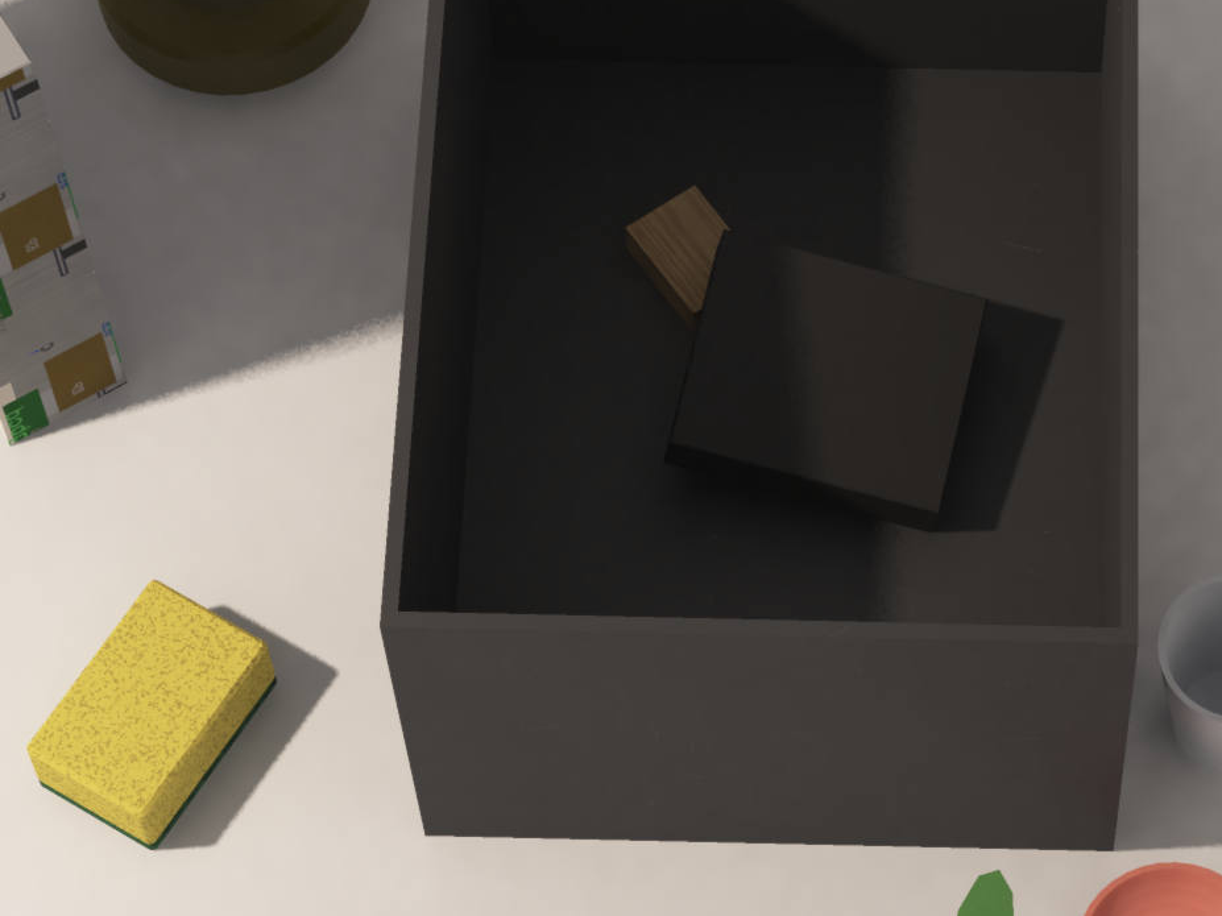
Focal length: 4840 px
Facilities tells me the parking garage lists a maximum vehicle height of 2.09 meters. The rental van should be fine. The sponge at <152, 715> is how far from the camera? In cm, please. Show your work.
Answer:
Physical size ≈ 10.2 cm
Opposite edges: (82, 810), (222, 617)
Size in the image = √((222 − 82)² + (810 − 617)²) = 238 px
Distance from the camera = focal length × physical size / size in the image = 4840 × 10.2 / 238 = 207.4 cm
